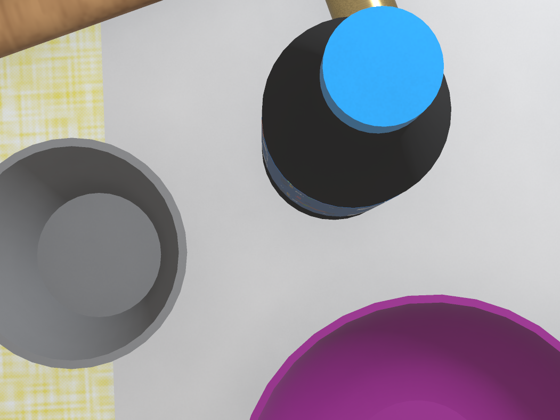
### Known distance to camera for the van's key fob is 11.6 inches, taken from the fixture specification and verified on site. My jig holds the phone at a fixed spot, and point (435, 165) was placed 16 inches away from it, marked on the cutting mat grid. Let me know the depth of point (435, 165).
16 inches

